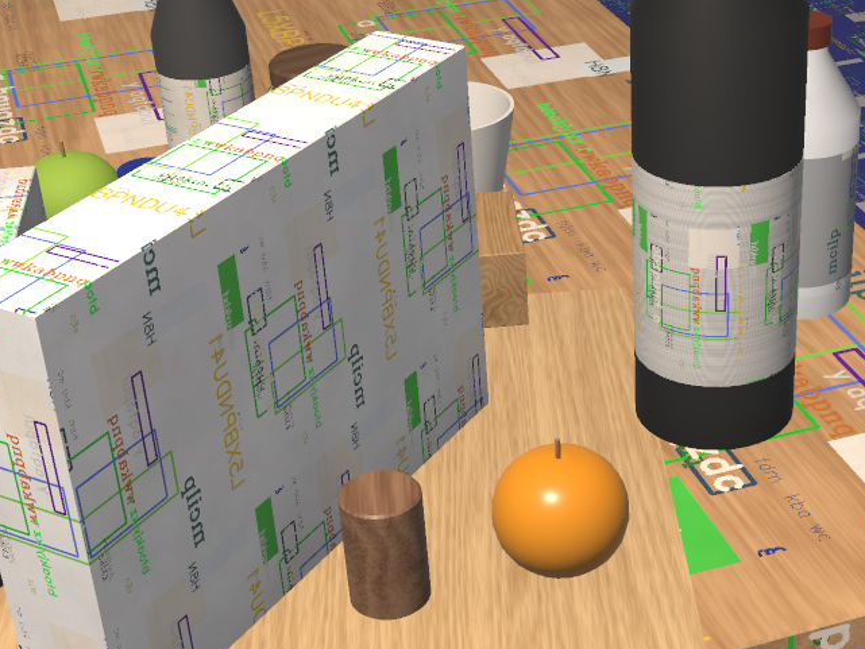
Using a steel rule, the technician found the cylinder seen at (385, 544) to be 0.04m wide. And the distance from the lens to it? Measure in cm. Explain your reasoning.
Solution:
Actual size = 4.0 cm (your figure)
Edge pixels: (344, 549), (426, 541)
Apparent size = sqrt((426 - 344)^2 + (549 - 541)^2) = 82 px
Focal length ≈ 1750 px
Distance = focal length * actual size / apparent size = 1750 * 4.0 / 82 = 85.4 cm
